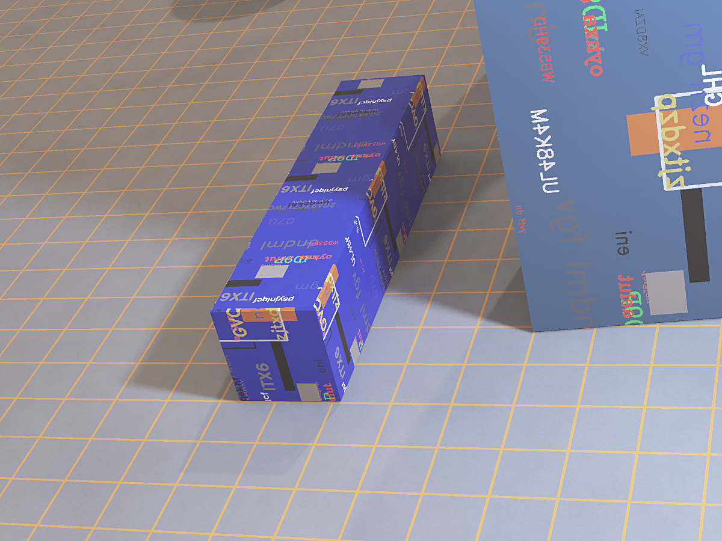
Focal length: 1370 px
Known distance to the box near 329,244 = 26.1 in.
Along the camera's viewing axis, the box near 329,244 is 26.1 in out.
